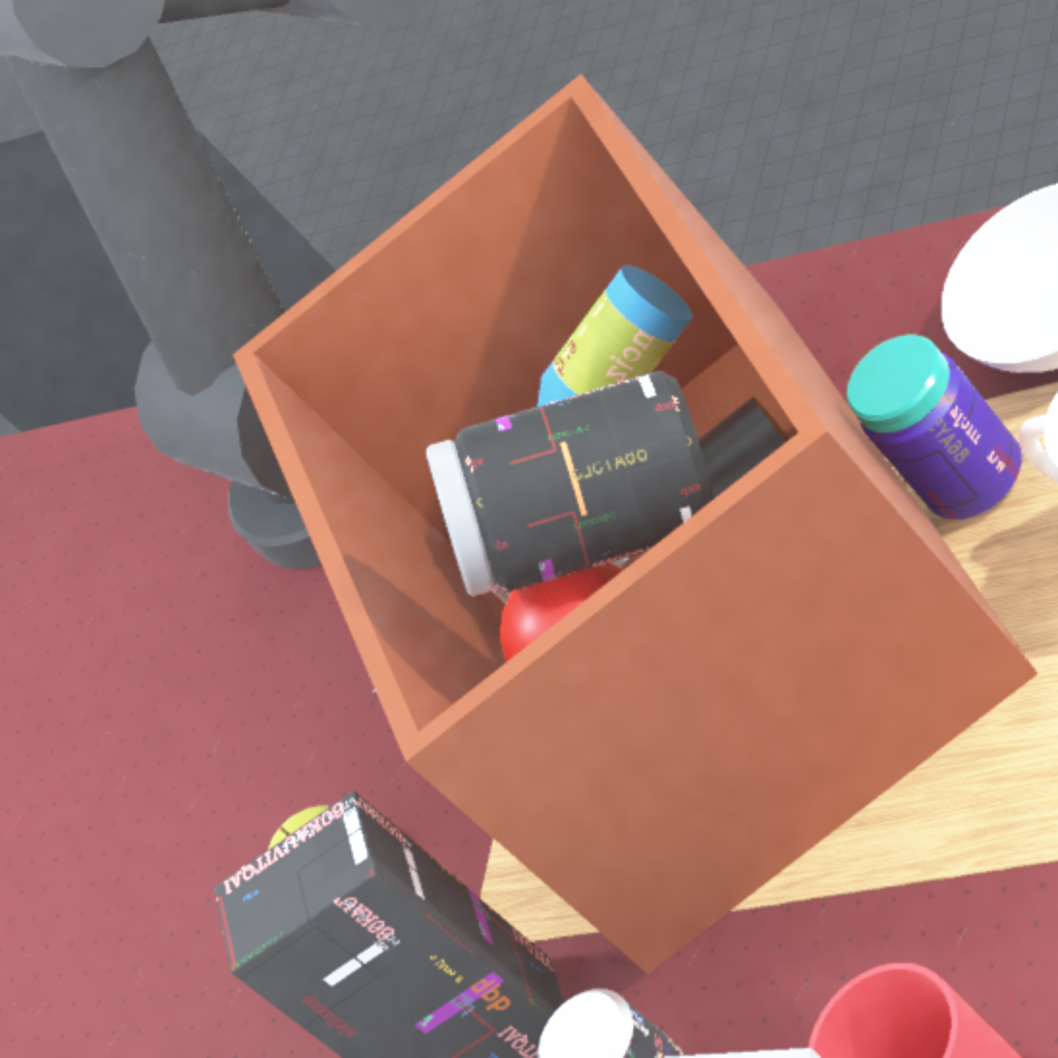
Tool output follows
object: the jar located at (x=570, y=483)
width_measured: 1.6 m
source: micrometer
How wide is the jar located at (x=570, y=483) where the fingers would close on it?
I think there's been a mix-up: it looks like 0.08 m, not 1.6 m.
